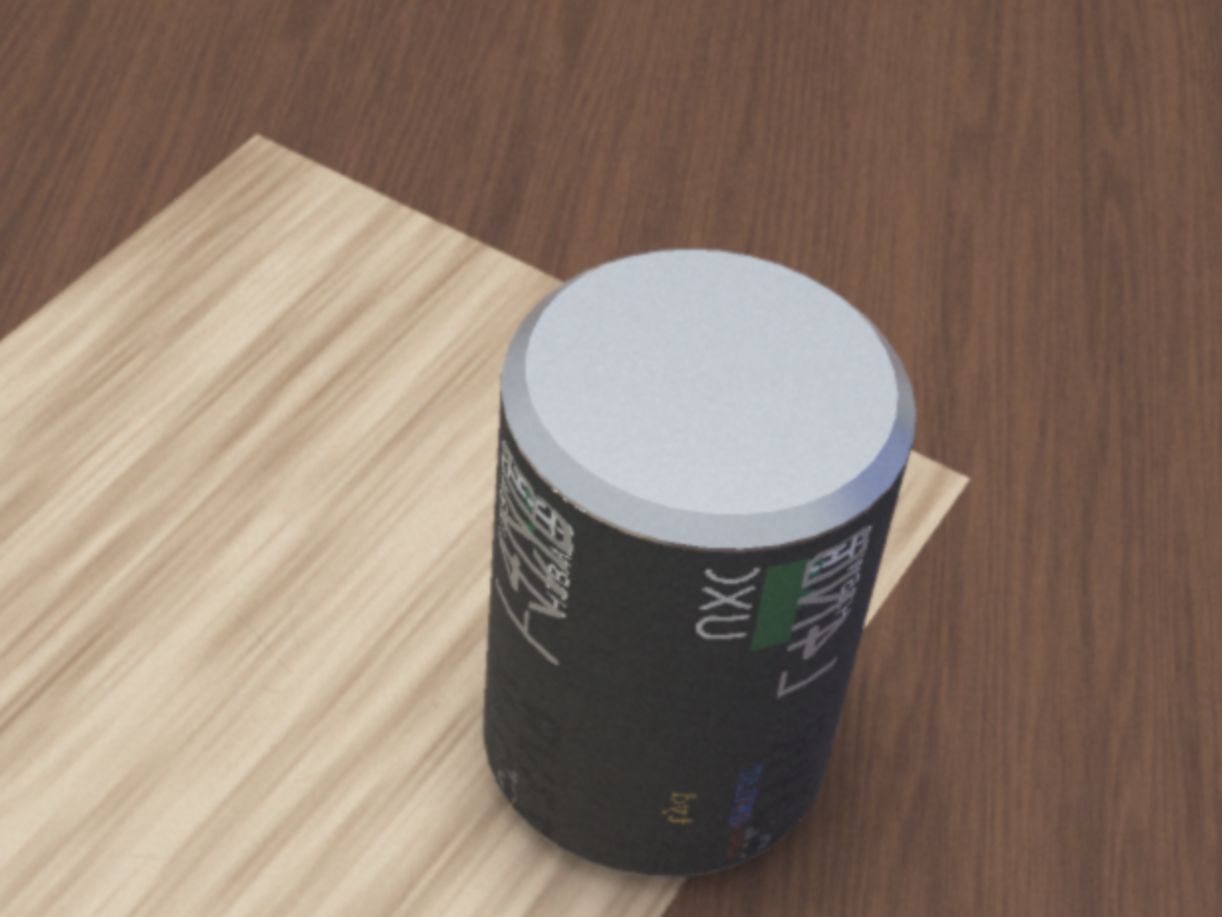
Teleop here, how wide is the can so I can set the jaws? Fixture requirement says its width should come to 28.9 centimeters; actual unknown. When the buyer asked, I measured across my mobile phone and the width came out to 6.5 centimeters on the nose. Around 7 centimeters.
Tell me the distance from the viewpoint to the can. Around 36.2 centimeters.
